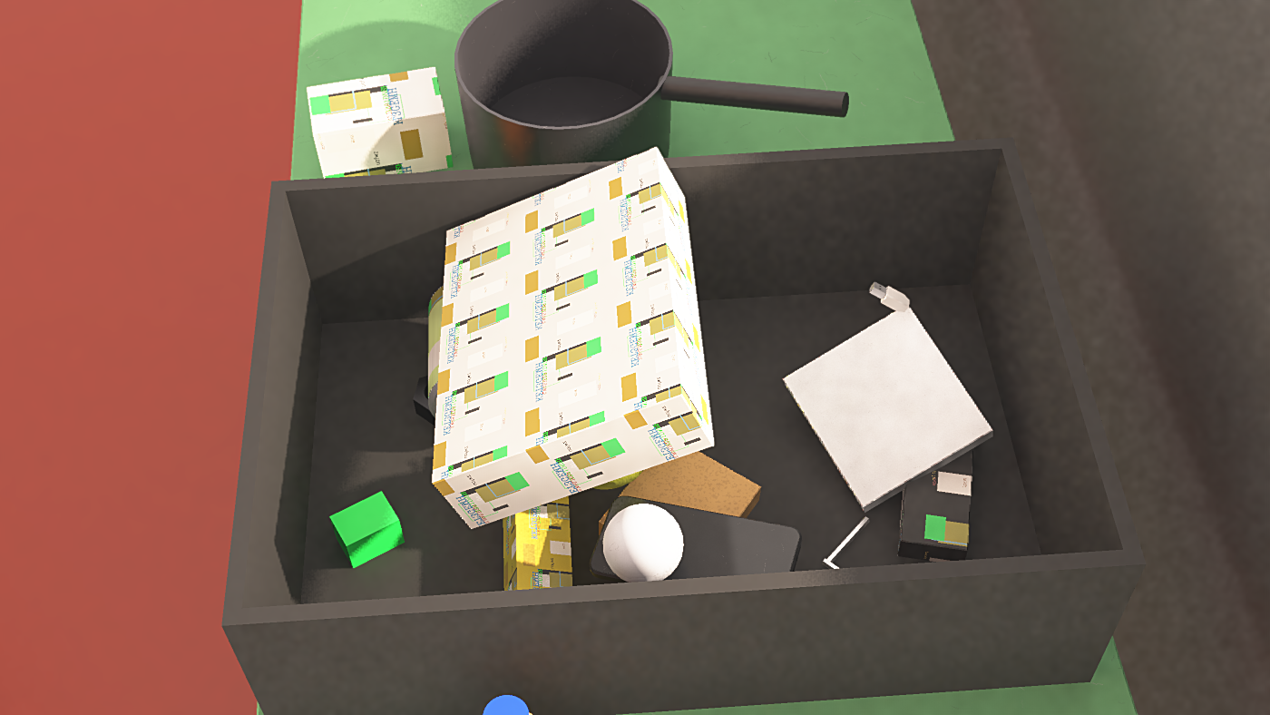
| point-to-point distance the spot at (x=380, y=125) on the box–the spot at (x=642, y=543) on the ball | 0.552 m |
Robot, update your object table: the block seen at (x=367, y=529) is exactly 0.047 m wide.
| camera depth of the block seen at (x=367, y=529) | 1.181 m |
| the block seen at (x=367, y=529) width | 0.047 m |
